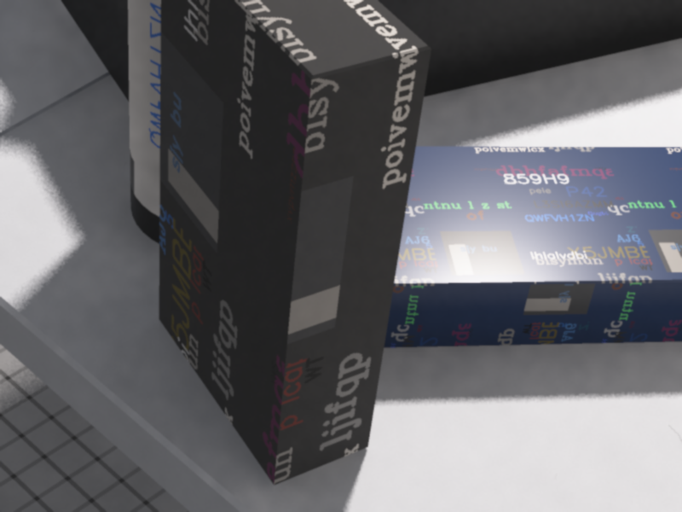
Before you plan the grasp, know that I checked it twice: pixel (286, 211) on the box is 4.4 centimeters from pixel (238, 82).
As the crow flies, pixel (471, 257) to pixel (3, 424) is 96.7 centimeters.
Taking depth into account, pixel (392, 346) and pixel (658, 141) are 21.9 centimeters apart.
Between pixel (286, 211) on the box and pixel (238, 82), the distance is 4.4 centimeters.
